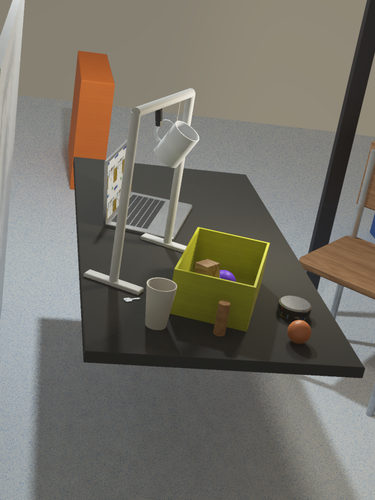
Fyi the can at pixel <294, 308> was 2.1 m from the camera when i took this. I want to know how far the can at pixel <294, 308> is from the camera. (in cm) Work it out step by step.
Distance from the camera ~ 210.0 cm, as given
So the depth is 210.0 cm.
